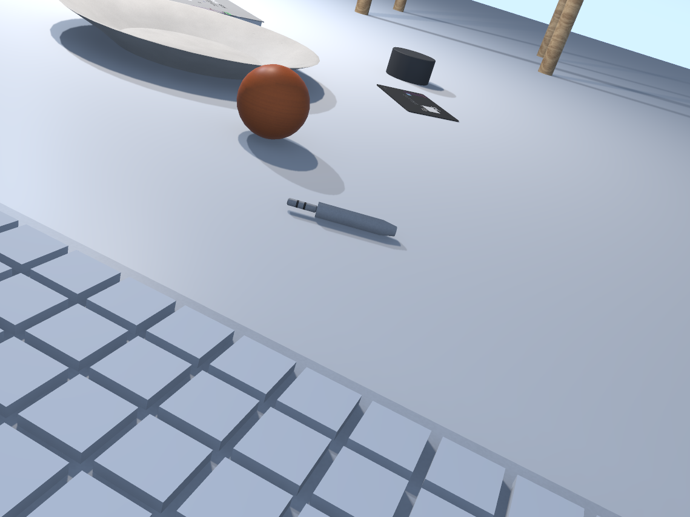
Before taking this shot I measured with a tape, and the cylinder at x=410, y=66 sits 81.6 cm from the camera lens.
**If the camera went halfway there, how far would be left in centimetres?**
That comes to 40.8 cm.

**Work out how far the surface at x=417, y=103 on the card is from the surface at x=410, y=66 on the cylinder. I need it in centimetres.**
Going straight from the surface at x=417, y=103 on the card to the surface at x=410, y=66 on the cylinder covers 12.7 cm.

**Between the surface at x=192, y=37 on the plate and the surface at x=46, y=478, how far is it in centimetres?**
Straight-line distance, the surface at x=192, y=37 on the plate to the surface at x=46, y=478: 62.1 cm.

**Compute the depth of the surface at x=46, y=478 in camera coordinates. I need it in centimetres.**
The distance between the lens and the surface at x=46, y=478 is 13.4 cm.

